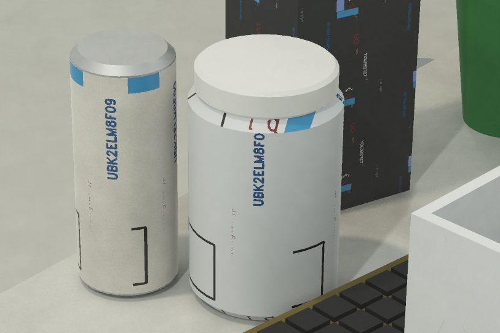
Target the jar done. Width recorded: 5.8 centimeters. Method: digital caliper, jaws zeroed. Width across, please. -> 5.8 centimeters.
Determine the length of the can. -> 10.5 centimeters.
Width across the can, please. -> 3.9 centimeters.
